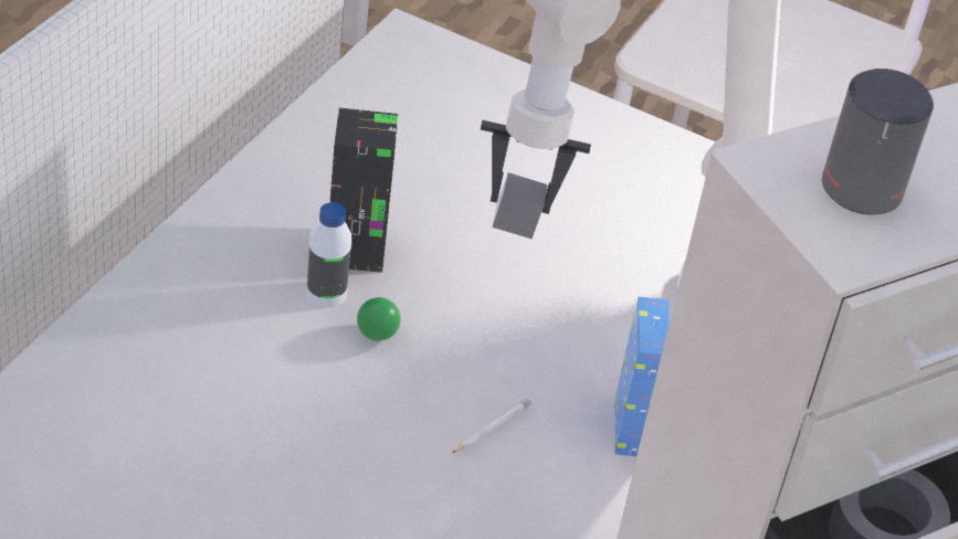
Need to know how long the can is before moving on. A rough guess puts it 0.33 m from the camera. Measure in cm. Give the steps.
Distance from the camera ≈ 163.5 cm
Endpoints: (853, 210), (899, 71)
Apparent size = √((899 - 853)² + (210 - 71)²) = 146 px
Focal length ≈ 1900 px
Real size = distance from the camera × apparent size / focal length = 163.5 × 146 / 1900 = 12.6 cm
